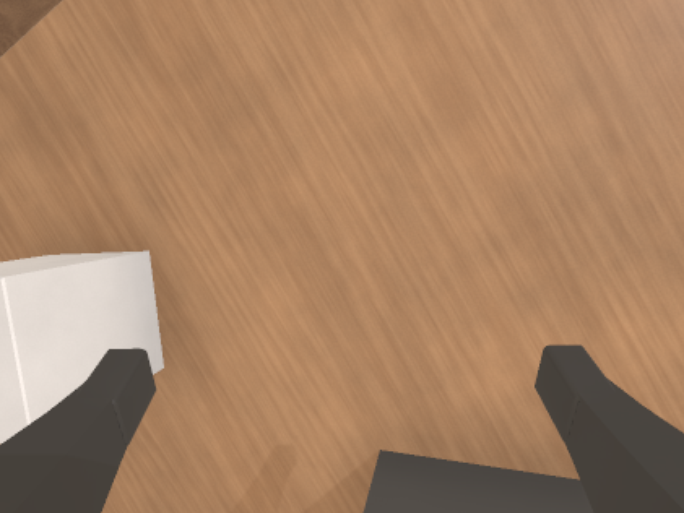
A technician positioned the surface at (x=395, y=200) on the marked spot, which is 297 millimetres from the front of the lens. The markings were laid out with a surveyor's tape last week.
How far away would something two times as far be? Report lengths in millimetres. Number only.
594
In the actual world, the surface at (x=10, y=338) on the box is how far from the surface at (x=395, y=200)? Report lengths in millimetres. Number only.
214
